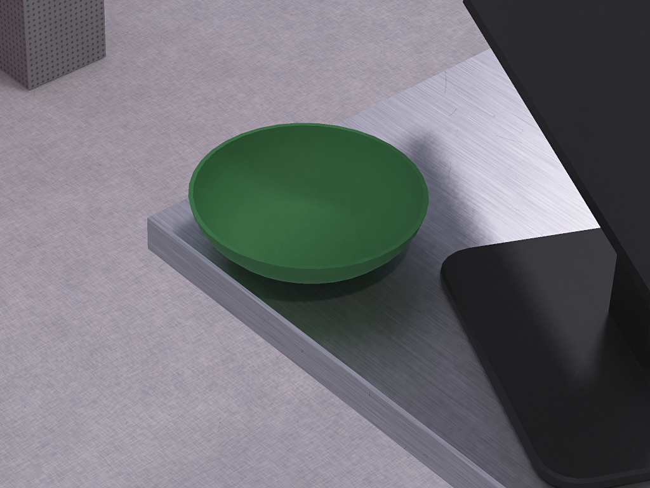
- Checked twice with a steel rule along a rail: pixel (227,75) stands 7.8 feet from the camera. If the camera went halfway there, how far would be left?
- 3.9 feet
